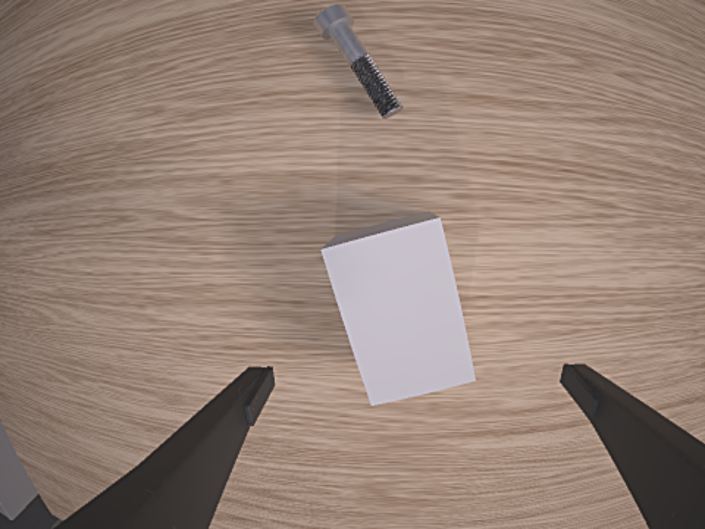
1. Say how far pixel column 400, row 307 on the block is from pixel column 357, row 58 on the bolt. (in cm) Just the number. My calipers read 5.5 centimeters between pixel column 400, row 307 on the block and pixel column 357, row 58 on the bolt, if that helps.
5.5
